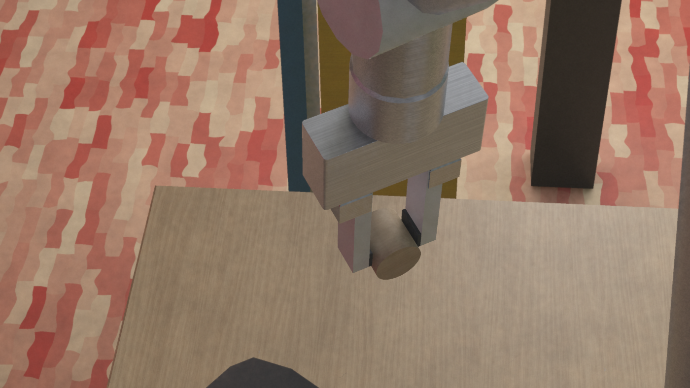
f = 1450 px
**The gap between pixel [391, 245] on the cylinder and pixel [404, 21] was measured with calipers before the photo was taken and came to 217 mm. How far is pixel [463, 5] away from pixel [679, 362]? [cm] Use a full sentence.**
Going straight from pixel [463, 5] to pixel [679, 362] covers 17.5 centimeters.

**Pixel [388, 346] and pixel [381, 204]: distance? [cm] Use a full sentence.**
Going straight from pixel [388, 346] to pixel [381, 204] covers 13.5 centimeters.

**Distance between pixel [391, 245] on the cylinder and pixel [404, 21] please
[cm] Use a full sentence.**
A straight line from pixel [391, 245] on the cylinder to pixel [404, 21] would be 21.7 centimeters long.

